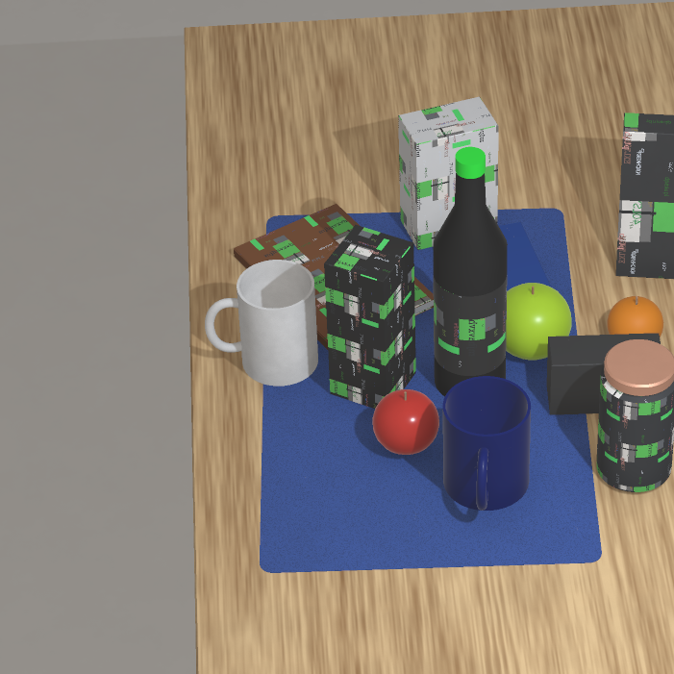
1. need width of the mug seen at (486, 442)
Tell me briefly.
Approximately 0.09 meters.
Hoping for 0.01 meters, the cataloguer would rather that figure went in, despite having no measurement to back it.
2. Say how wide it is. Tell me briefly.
About 0.09 meters across.
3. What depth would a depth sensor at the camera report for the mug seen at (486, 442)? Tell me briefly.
The mug seen at (486, 442) sits about 2.57 meters away.
